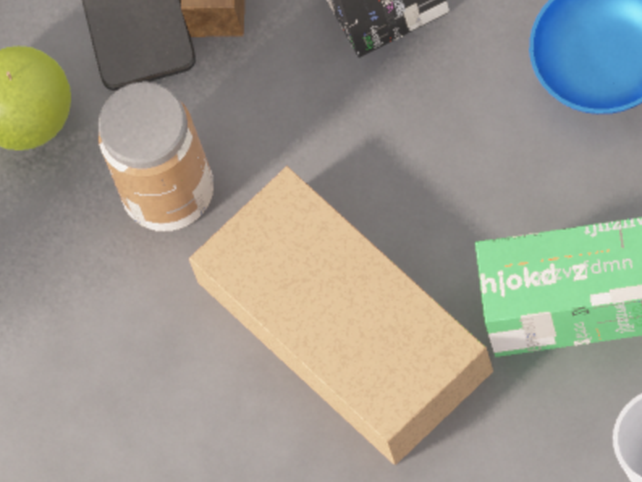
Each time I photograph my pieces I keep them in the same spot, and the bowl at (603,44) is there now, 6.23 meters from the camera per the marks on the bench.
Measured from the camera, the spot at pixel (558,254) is 6.07 meters away.
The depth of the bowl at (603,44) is 6.23 meters.
